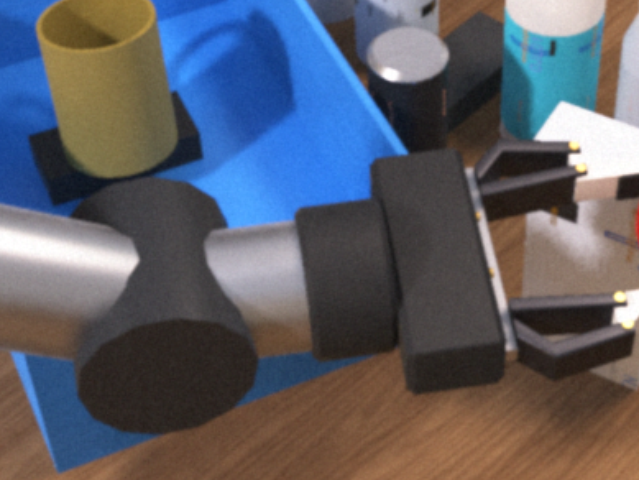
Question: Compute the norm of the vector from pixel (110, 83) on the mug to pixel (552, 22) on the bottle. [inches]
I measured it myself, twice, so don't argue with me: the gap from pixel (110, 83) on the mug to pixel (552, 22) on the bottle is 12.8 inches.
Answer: 12.8 inches

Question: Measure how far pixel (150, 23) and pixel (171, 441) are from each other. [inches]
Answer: about 11.9 inches

